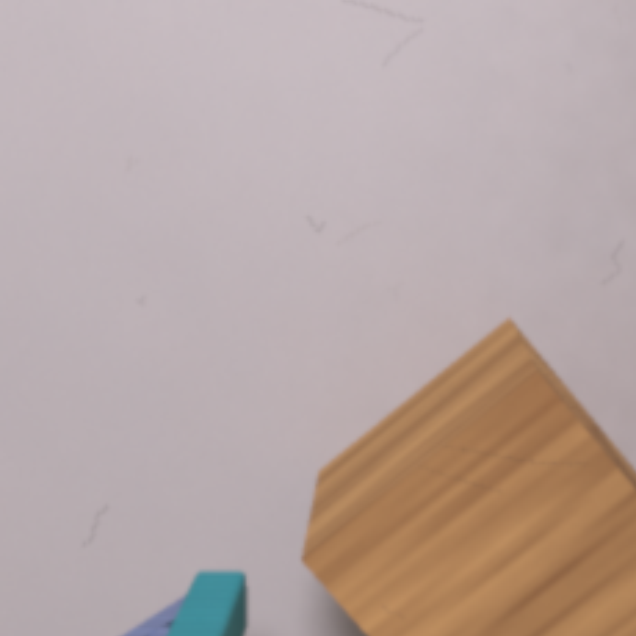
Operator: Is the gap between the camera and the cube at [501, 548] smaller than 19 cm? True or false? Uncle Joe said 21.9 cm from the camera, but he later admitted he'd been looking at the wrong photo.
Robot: True.
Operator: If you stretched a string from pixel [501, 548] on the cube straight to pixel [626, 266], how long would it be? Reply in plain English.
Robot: A straight line from pixel [501, 548] on the cube to pixel [626, 266] would be 5.6 cm long.
